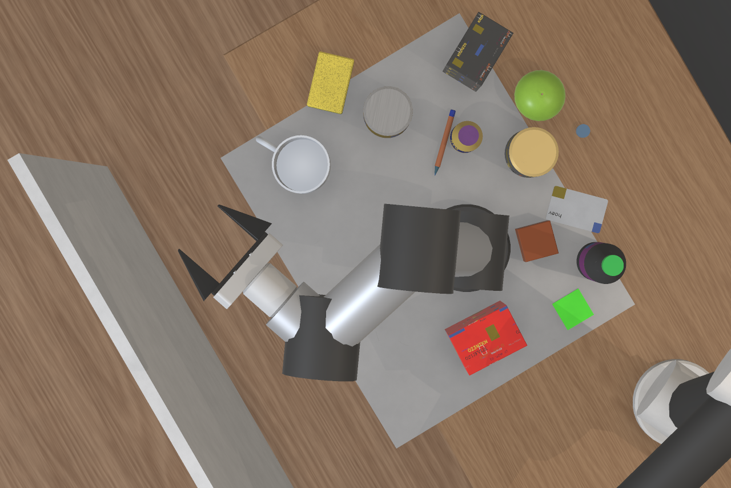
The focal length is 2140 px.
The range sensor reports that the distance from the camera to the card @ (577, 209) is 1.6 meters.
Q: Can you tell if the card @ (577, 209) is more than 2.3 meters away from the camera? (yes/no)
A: No
